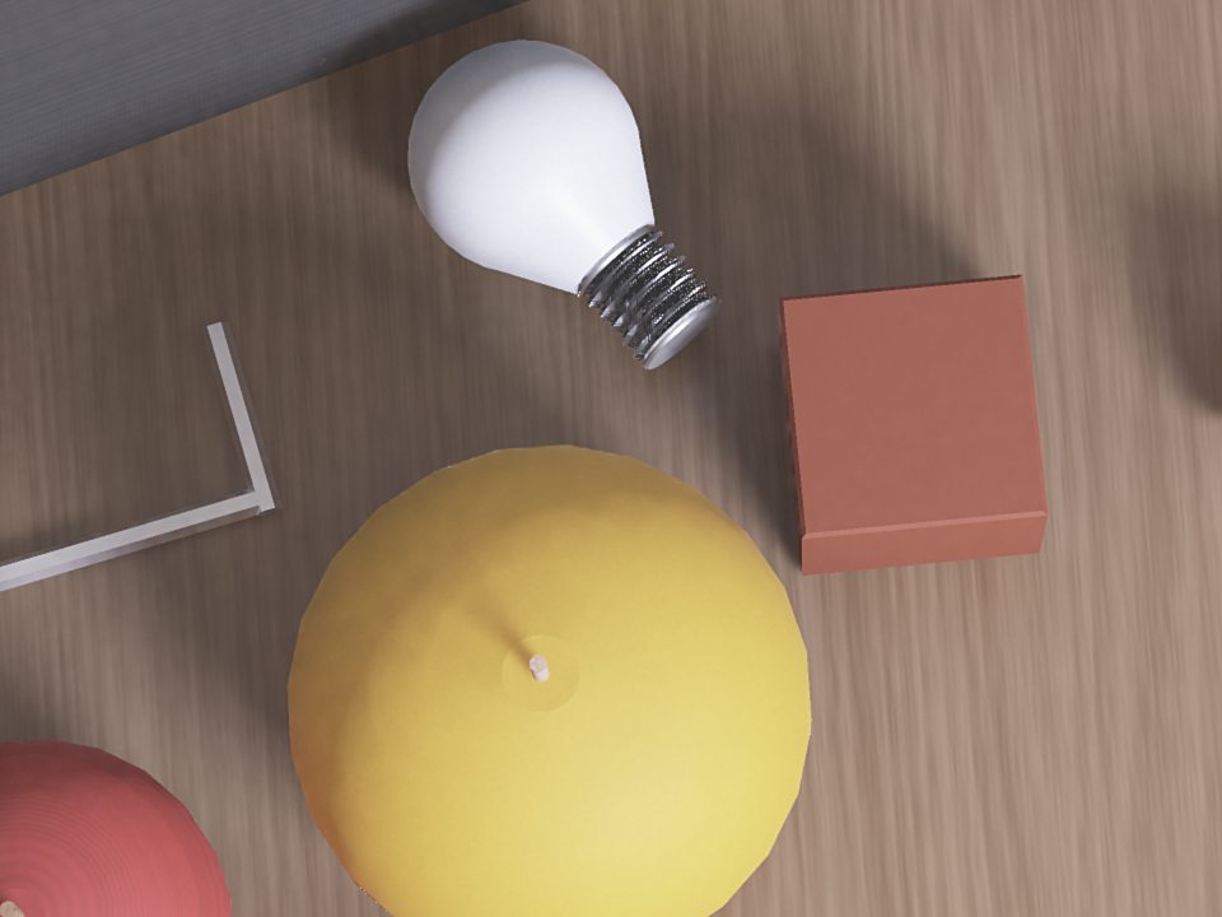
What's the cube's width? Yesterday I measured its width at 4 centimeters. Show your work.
Actual span = 4.0 cm, as given
There's nothing to calculate: the width is 4.0 cm.
